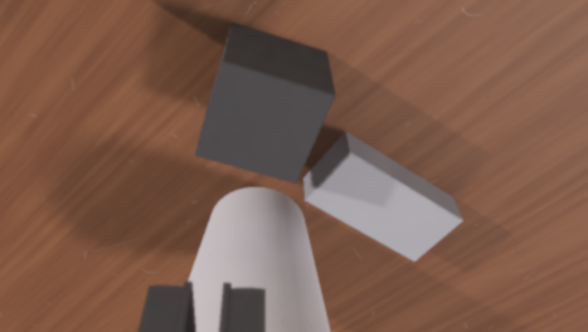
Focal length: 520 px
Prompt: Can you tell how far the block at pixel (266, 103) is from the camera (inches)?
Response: 7.4 inches

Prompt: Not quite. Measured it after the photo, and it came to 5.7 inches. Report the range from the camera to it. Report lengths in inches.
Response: 5.7 inches

